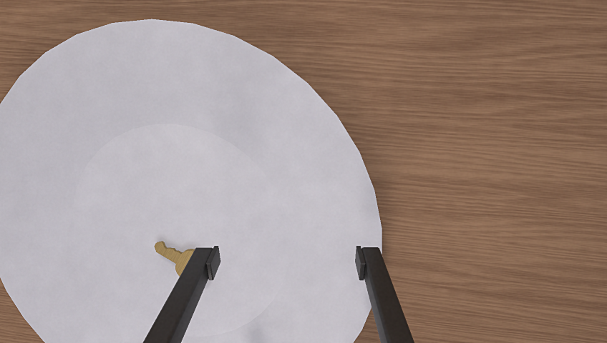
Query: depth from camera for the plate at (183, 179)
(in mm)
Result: Estimated at 183 millimeters.
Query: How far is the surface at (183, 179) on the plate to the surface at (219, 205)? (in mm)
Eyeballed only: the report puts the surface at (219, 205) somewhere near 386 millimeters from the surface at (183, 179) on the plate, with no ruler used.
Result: Around 28 millimeters.
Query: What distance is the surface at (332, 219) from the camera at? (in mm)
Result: The camera is 170 millimeters from the surface at (332, 219).
